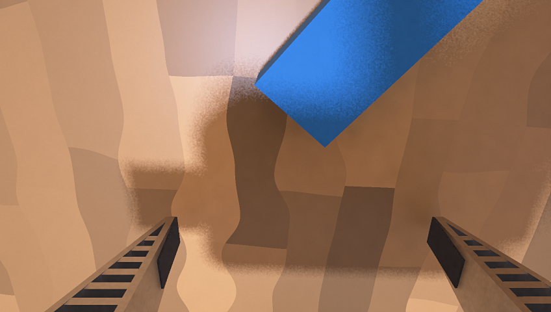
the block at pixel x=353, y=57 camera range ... 3.1 inches.
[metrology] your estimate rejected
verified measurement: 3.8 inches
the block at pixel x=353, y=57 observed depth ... 3.8 inches.
